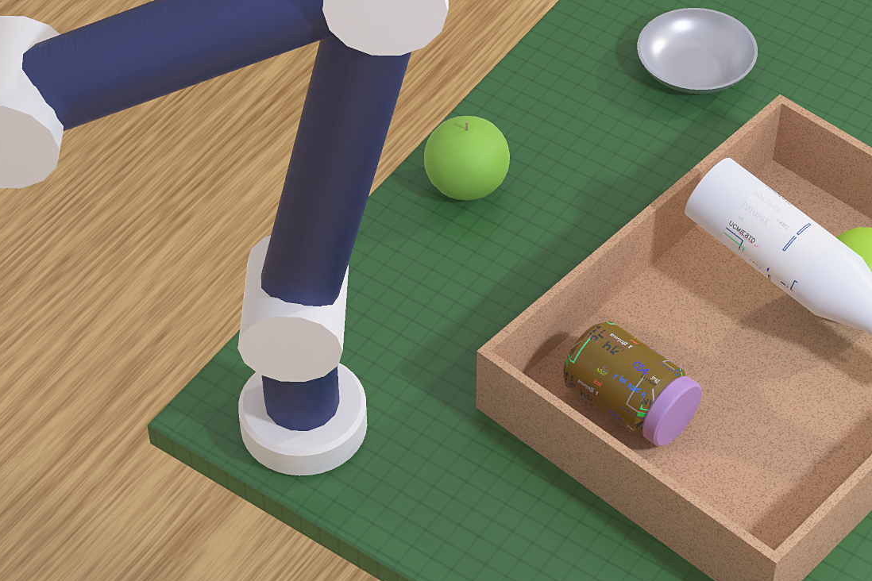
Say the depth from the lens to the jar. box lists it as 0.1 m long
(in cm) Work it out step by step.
Real size ≈ 10.0 cm (your figure)
Opposite edges: (574, 345), (689, 422)
Size in the image = √((689 - 574)² + (422 - 345)²) = 138 px
Focal length ≈ 2180 px
Distance from the camera = focal length · real size / size in the image = 2180 · 10.0 / 138 = 158.0 cm
